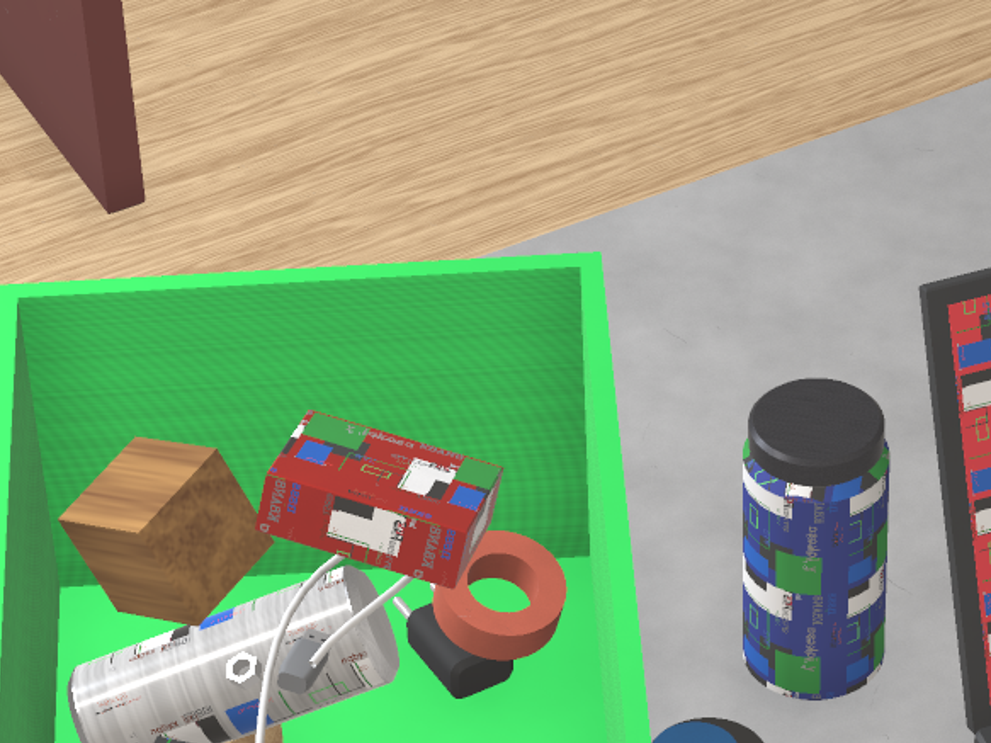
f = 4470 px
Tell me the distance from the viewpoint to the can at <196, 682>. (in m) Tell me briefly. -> Roughly 1.88 m from the viewpoint.
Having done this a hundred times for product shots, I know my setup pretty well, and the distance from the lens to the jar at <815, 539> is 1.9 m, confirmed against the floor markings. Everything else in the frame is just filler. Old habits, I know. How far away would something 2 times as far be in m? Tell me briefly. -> Going by the figure you gave, it's 3.8 m.
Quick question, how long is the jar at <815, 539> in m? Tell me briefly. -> 0.15 m end to end.
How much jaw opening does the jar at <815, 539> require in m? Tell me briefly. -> 0.06 m wide.
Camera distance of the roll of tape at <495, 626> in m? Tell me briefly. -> Depth: 1.94 m.
